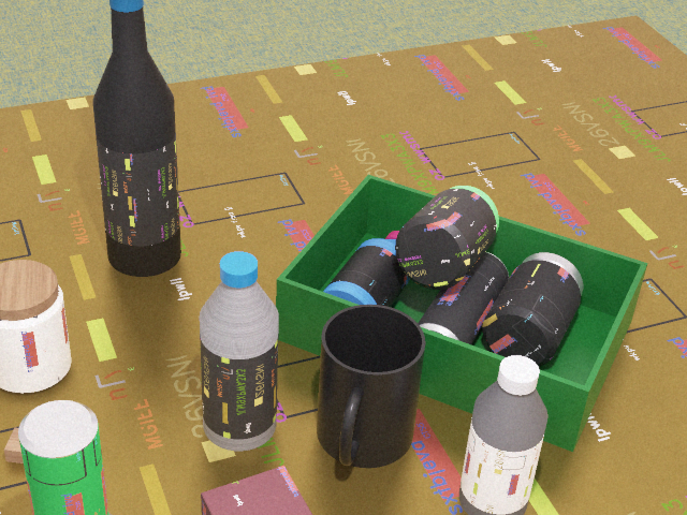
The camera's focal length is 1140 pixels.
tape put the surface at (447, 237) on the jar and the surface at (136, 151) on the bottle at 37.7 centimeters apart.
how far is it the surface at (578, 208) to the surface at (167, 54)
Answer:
290.4 centimeters
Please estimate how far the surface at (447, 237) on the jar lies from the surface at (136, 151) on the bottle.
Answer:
37.7 centimeters
